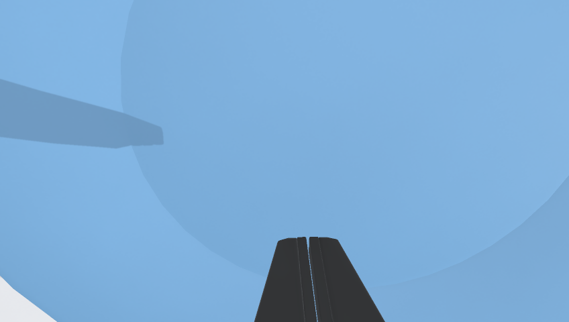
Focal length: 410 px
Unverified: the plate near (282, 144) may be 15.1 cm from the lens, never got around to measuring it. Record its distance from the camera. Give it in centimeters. Looks like 12.1 cm.
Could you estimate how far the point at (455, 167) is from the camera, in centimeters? Depth: 12.8 cm.
